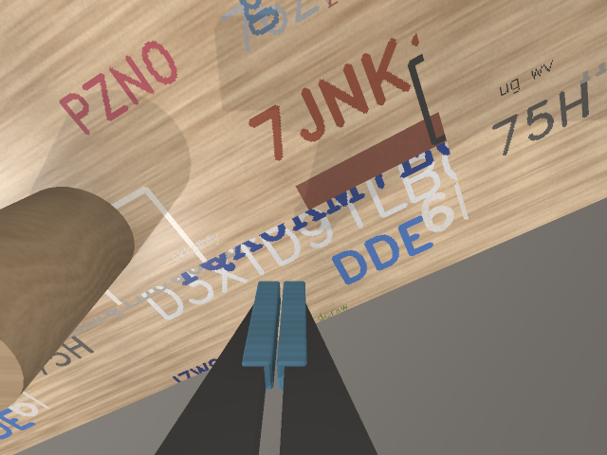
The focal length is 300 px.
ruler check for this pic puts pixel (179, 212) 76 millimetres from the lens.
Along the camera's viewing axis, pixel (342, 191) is 76 millimetres out.
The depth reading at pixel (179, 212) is 76 millimetres.
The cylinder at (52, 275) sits 52 millimetres from the camera.
